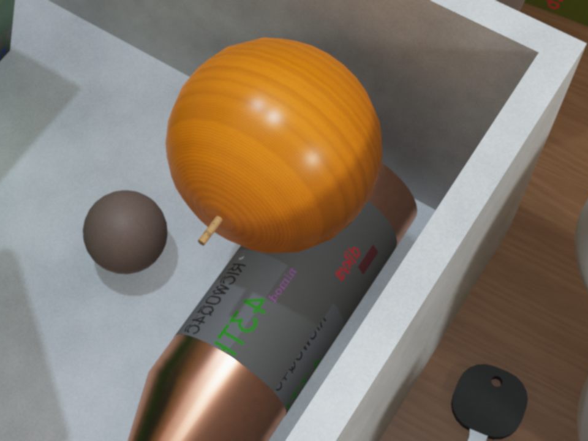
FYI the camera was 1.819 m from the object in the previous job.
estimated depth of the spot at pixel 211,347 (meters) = 0.336
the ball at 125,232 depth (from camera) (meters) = 0.373
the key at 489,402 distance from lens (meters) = 0.375
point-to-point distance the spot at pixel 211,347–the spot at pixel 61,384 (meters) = 0.074
